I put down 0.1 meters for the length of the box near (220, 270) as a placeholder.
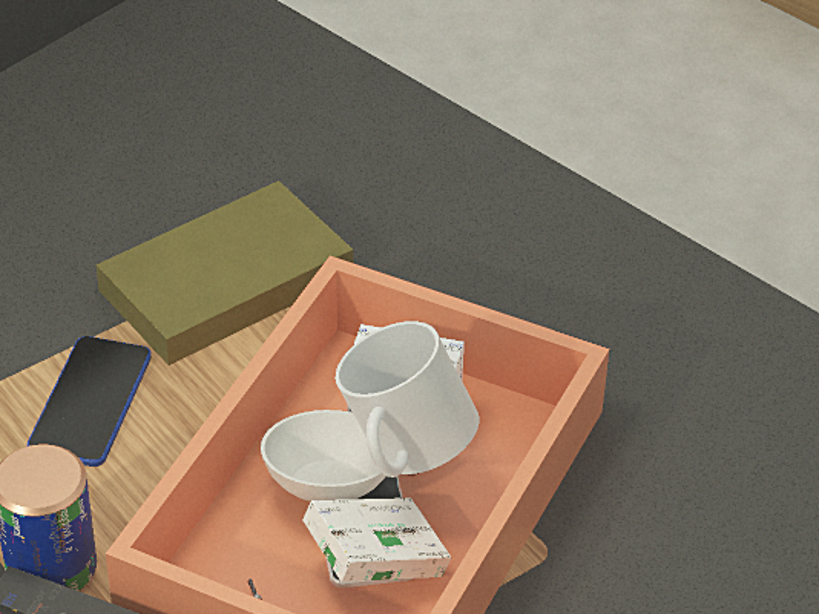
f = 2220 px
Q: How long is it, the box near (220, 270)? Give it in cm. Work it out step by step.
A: Distance ≈ 199.7 cm
Edges: (124, 319), (323, 222)
Apparent size = √((323 − 124)² + (319 − 222)²) = 221 px
Physical size = distance × apparent size ÷ focal length = 199.7 × 221 ÷ 2220 = 19.9 cm
